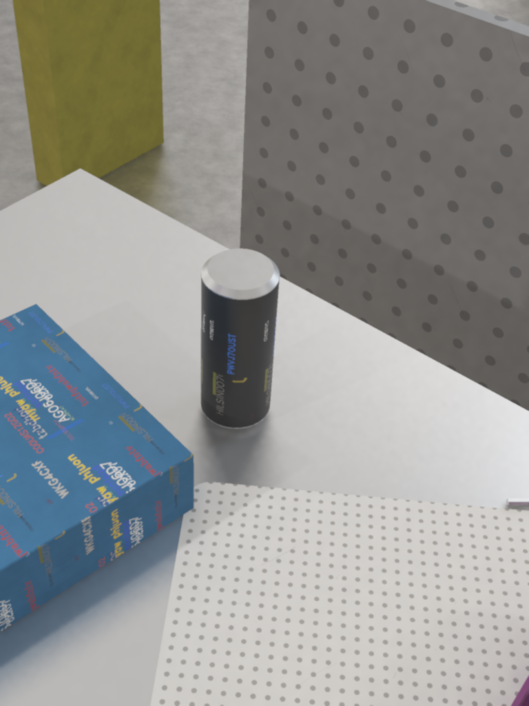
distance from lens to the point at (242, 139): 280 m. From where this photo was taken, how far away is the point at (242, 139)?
I think there's been a mix-up: it looks like 280.5 centimetres, not 280 m.
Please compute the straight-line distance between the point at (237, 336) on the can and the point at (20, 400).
15.4 centimetres
